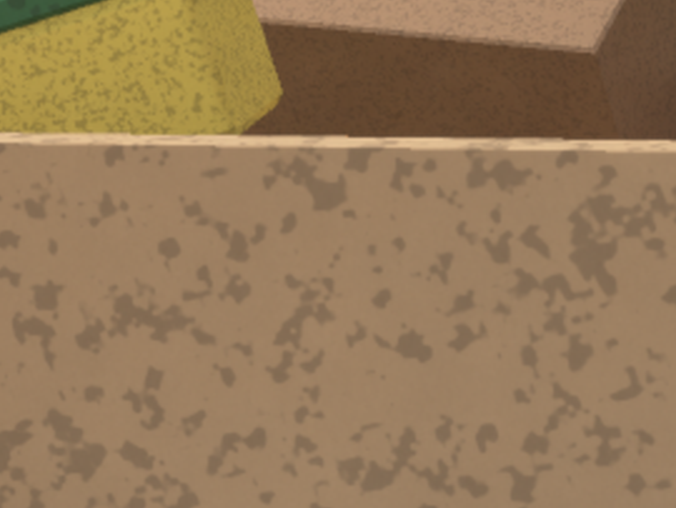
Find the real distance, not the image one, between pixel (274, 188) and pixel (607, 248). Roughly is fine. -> about 5 cm
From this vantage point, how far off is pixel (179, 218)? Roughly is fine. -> about 25 cm
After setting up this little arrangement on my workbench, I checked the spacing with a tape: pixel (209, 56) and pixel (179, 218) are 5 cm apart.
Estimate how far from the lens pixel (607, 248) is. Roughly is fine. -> about 24 cm
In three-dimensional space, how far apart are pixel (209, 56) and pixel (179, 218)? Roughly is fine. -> 5 cm
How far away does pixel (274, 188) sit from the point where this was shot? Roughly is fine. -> about 25 cm
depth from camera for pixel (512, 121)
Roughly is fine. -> about 40 cm
